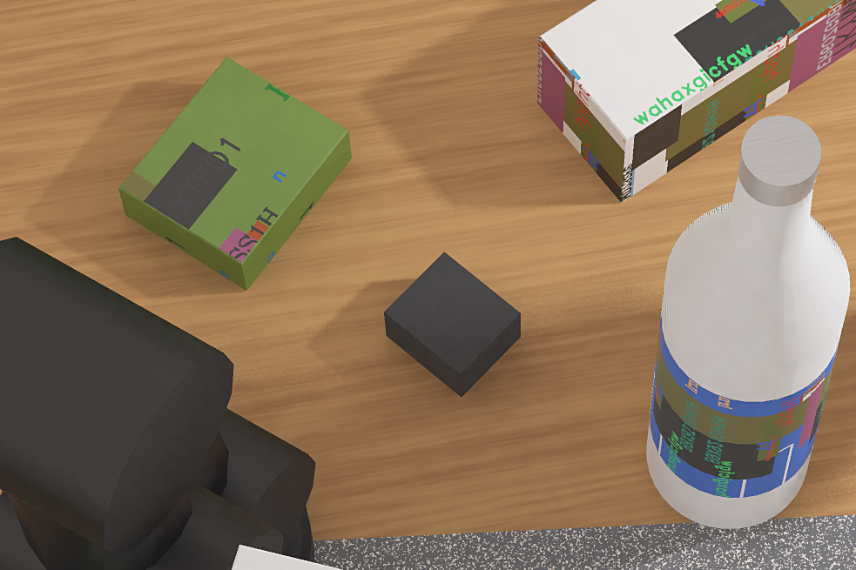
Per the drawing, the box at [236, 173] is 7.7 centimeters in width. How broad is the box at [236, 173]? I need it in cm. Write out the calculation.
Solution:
Real span ≈ 7.7 cm (your figure)
There's nothing to calculate: the width is 7.7 cm.
